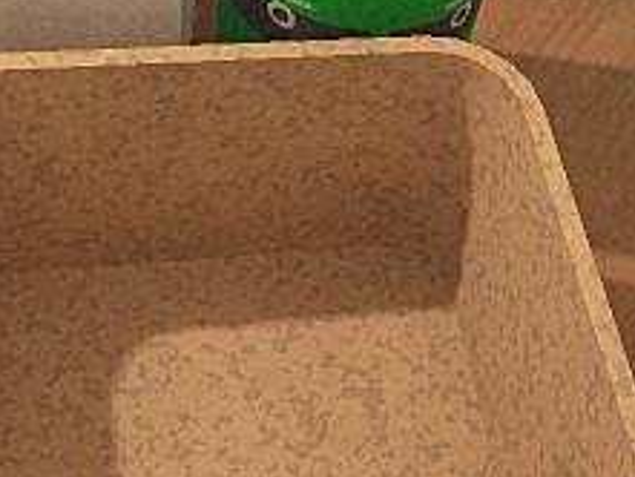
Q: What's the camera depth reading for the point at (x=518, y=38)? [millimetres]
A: Roughly 300 millimetres
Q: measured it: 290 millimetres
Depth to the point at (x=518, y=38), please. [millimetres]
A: 290 millimetres
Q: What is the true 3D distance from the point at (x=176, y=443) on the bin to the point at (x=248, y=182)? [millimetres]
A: Roughly 49 millimetres
